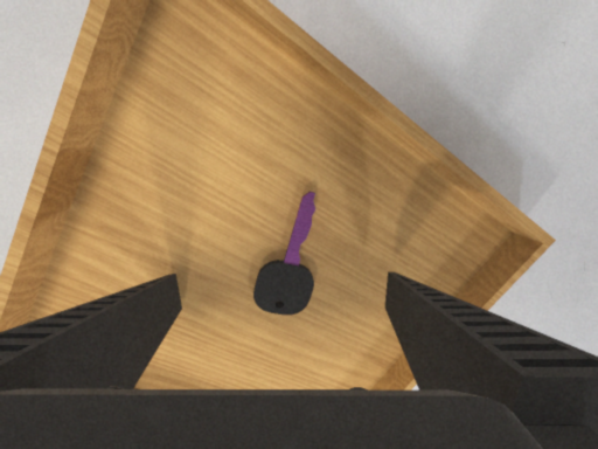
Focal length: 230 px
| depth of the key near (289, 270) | 98mm |
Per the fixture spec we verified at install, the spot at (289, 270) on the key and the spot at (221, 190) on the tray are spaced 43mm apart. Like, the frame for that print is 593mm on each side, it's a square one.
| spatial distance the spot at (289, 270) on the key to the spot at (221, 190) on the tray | 43mm |
